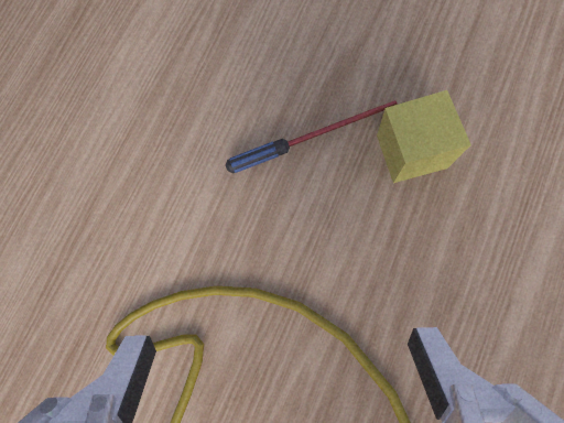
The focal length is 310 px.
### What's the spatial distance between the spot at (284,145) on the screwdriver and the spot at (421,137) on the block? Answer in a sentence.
The distance is about 8.9 centimetres.

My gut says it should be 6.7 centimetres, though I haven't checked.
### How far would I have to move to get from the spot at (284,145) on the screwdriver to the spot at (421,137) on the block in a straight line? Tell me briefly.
Just about 8.9 centimetres.

